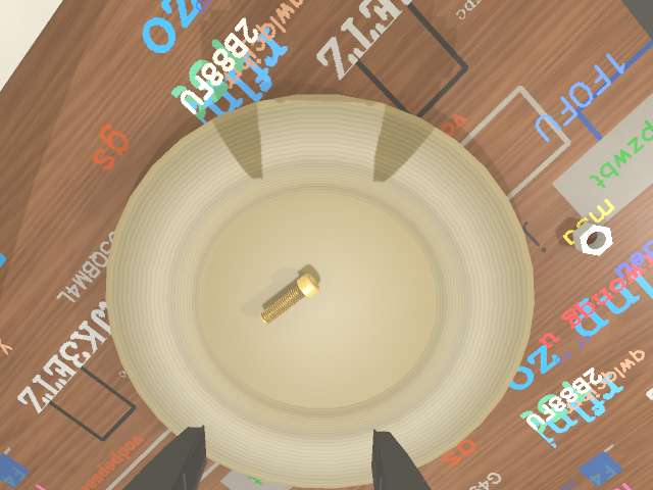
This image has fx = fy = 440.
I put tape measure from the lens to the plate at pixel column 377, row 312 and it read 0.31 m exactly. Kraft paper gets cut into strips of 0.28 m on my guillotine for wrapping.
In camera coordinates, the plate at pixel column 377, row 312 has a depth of 0.31 m.
